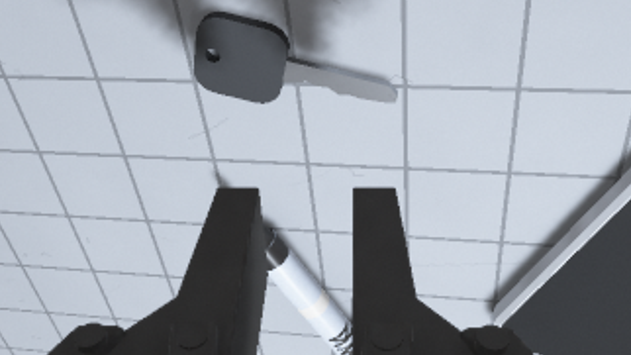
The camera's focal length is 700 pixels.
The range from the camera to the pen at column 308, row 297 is 229 mm.
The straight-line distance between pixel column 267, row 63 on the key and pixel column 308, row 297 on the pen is 86 mm.
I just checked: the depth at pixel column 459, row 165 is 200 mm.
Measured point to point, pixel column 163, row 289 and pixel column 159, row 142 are 75 mm apart.
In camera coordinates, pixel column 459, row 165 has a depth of 200 mm.
